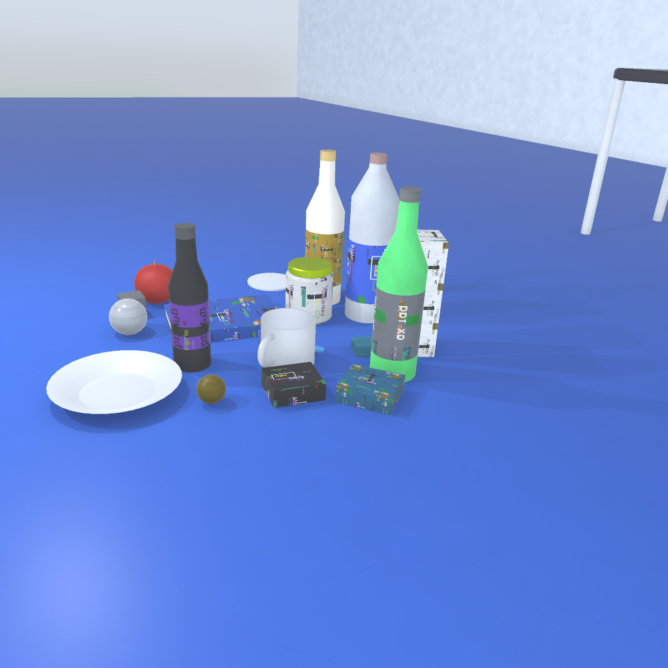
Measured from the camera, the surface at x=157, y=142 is 3.035 m away.
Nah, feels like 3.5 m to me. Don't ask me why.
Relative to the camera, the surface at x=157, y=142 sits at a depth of 3.035 m.
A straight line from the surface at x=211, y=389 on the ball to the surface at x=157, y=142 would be 2.48 m long.
